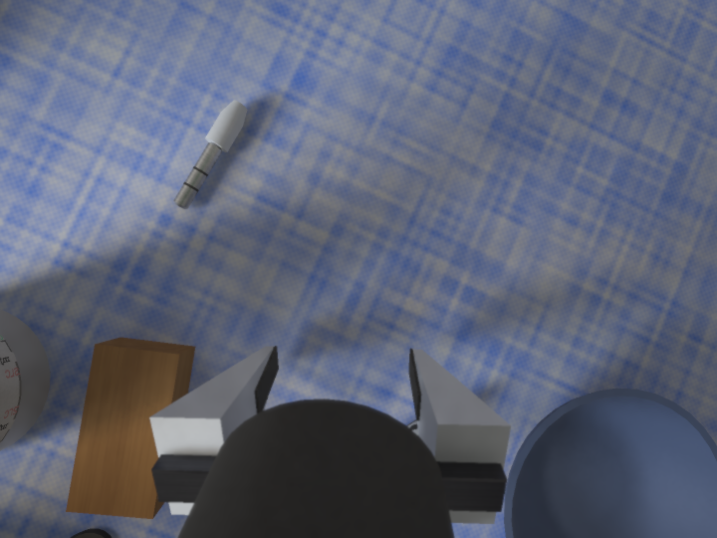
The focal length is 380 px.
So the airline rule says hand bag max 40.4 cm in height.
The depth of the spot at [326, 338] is 16.7 cm.
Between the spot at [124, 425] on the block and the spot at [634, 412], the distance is 20.7 cm.
